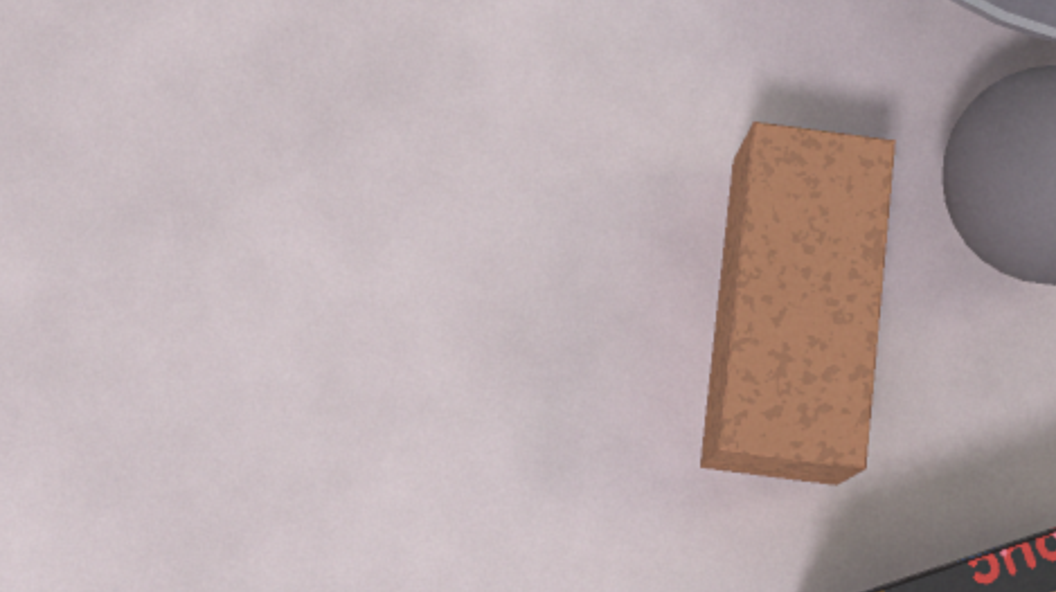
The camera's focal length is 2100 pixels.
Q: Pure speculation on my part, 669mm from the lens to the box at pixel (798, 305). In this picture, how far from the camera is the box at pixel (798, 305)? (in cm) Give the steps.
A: Real span ≈ 4.8 cm
Endpoints: (720, 295), (879, 312)
Apparent span = √((879 - 720)² + (312 - 295)²) = 160 px
Distance = focal length · real span / apparent span = 2100 · 4.8 / 160 = 63.0 cm
